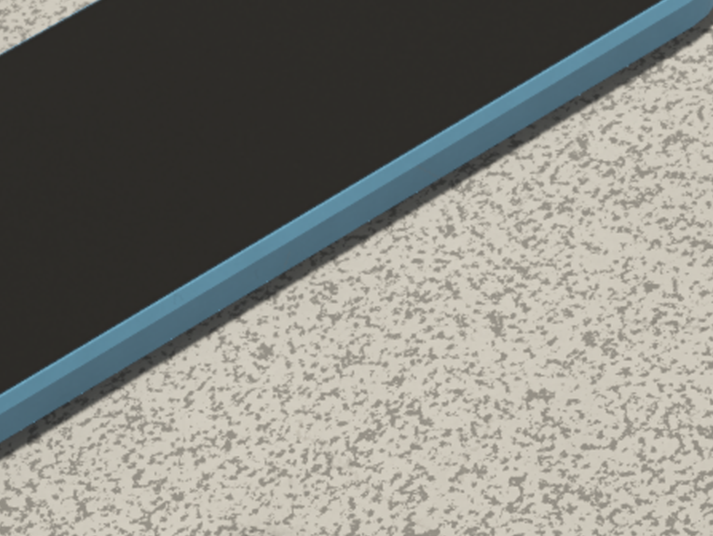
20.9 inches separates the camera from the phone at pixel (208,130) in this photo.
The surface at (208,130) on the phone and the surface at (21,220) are 1.7 inches apart.
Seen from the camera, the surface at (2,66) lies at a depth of 22.1 inches.
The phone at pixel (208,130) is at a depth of 20.9 inches.
